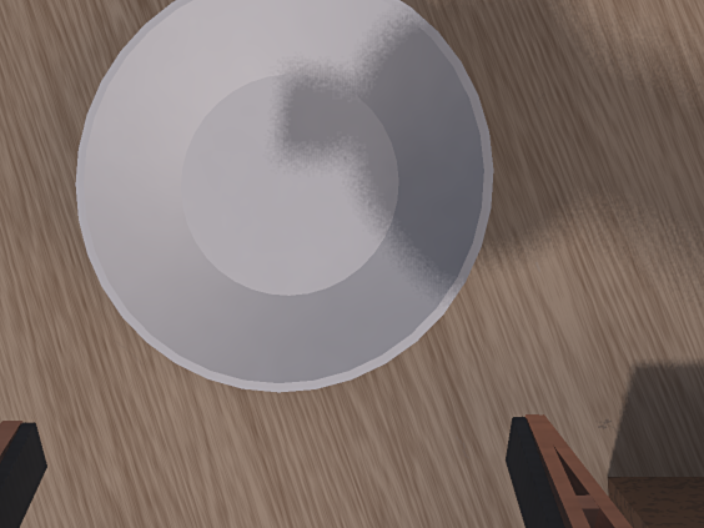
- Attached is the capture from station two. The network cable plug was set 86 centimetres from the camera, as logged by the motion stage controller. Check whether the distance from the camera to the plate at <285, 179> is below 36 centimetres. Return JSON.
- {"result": true}
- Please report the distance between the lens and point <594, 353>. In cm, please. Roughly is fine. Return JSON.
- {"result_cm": 25}
